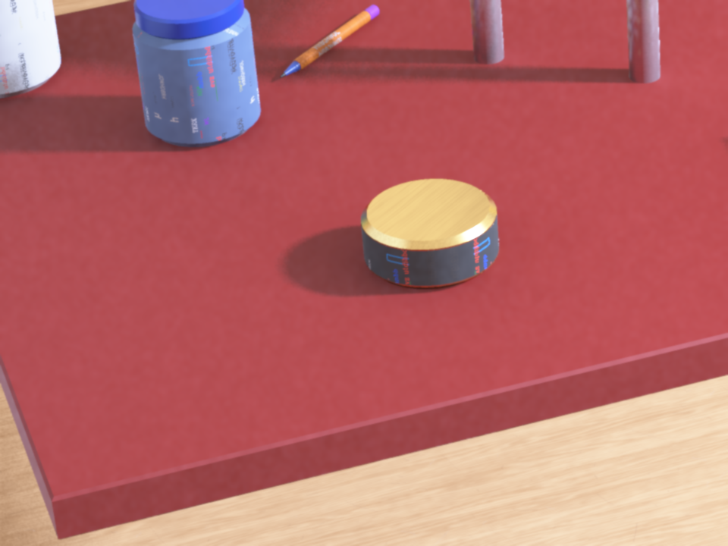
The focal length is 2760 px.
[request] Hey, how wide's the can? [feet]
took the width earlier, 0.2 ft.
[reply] Using the given value, 0.2 ft.
